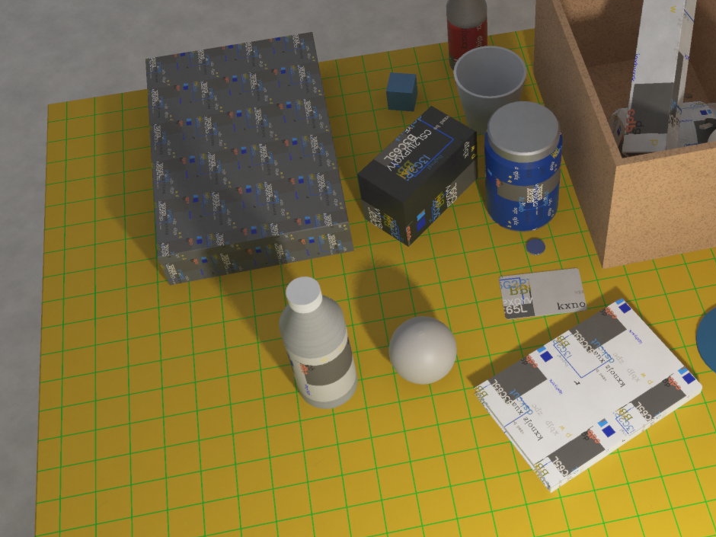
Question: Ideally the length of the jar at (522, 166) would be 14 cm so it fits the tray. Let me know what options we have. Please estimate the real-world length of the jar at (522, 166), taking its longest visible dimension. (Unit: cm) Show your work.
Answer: Depth: about 113.5 cm
Endpoints: (523, 101), (523, 231)
Size in pixels = 231 - 101 = 130 px
Focal length: about 1070 px
Actual size = depth * size in pixels / focal length = 113.5 * 130 / 1070 = 13.8 cm
